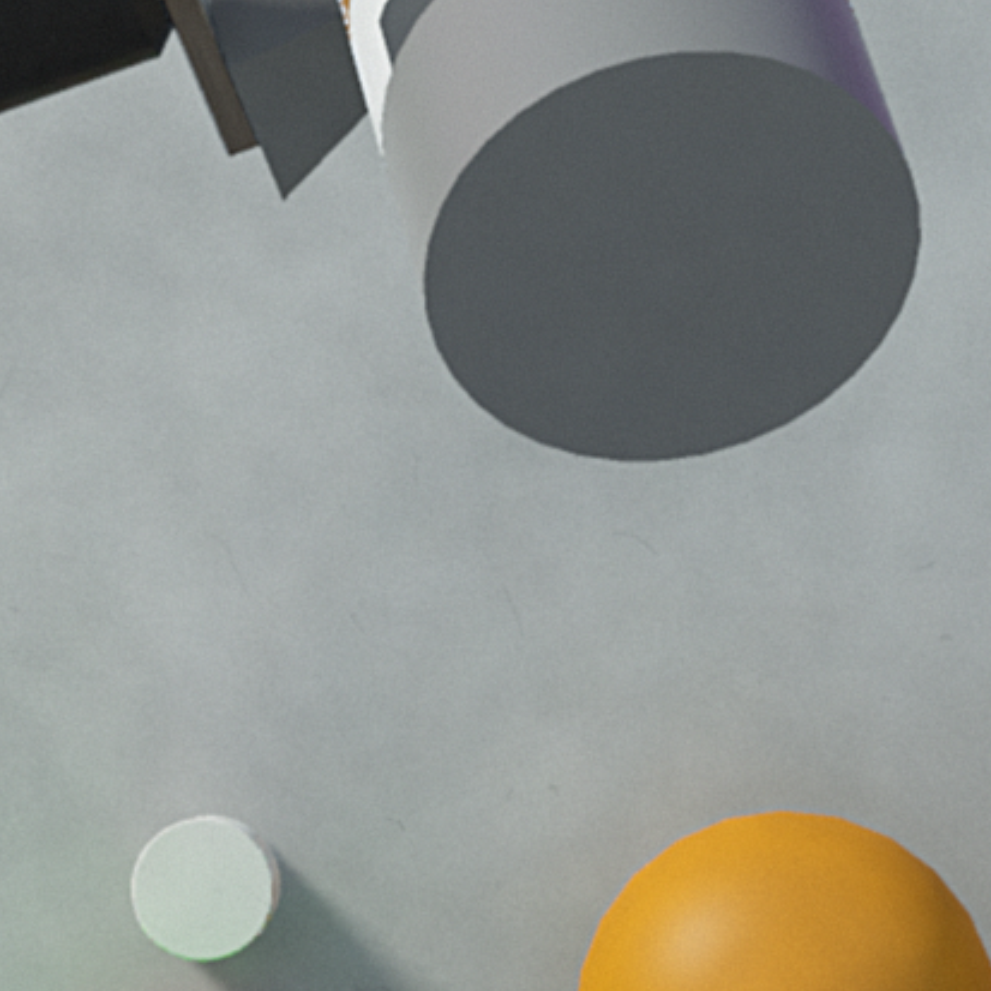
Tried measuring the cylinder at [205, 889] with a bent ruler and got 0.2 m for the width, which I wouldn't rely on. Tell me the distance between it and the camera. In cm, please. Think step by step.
Physical size ≈ 2.8 cm
Edge pixels: (133, 887), (279, 887)
Size in the image = 279 - 133 = 146 px
Focal length ≈ 8570 px
Depth = focal length * physical size / size in the image = 8570 * 2.8 / 146 = 164.4 cm
